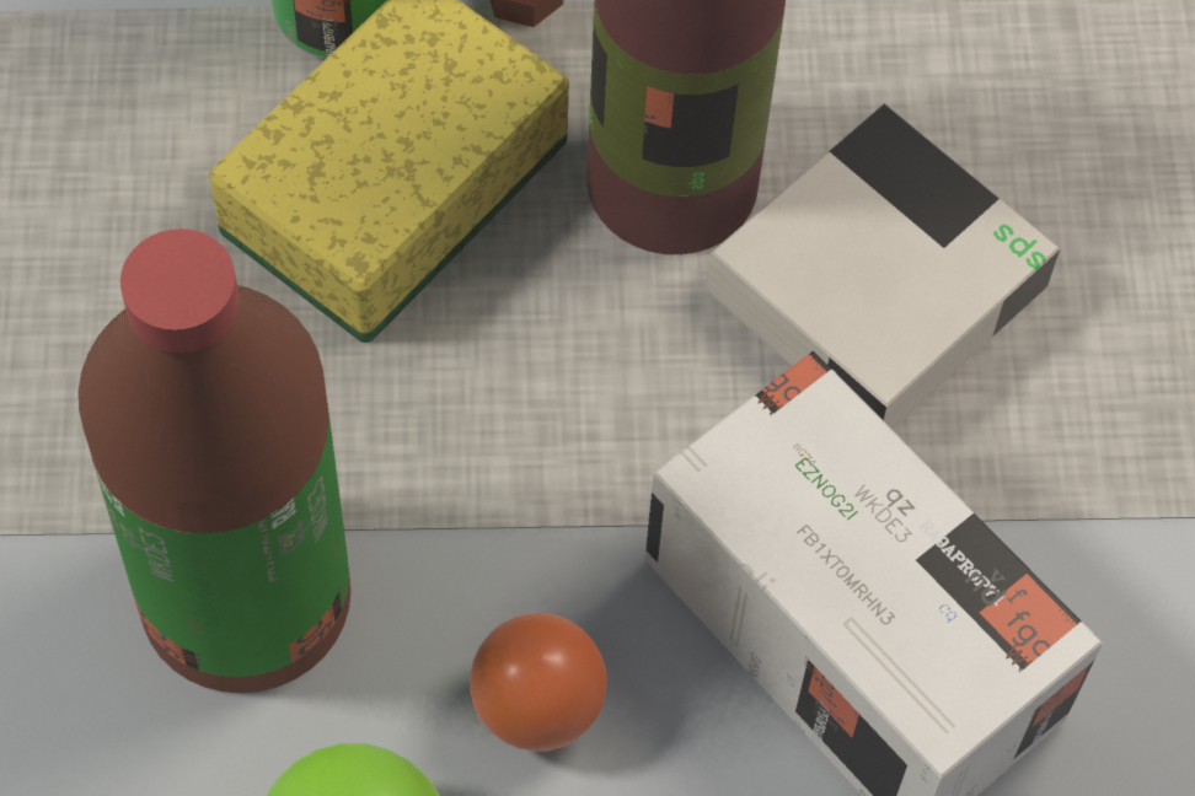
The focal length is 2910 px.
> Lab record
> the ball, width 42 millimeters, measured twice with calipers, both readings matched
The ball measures 42 millimeters across.
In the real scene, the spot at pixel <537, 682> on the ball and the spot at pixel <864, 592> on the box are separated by 103 millimeters, point to point.
